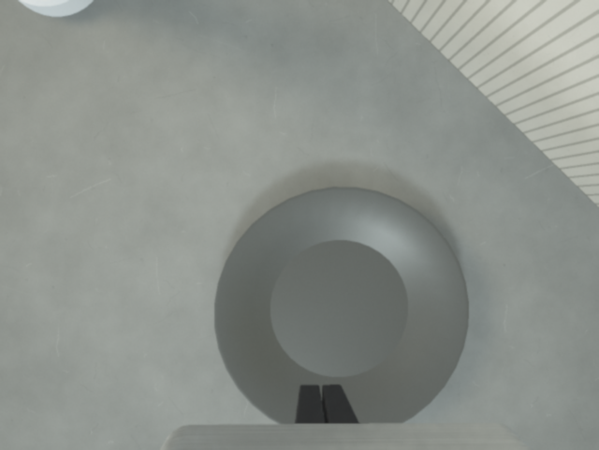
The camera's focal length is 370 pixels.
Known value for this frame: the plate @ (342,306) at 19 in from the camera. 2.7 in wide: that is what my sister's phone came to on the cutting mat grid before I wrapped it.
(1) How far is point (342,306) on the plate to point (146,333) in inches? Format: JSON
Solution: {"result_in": 10}
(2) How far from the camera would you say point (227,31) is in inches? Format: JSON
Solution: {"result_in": 18}
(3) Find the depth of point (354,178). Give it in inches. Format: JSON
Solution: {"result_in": 19}
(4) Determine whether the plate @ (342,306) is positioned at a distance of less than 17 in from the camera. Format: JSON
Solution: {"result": false}
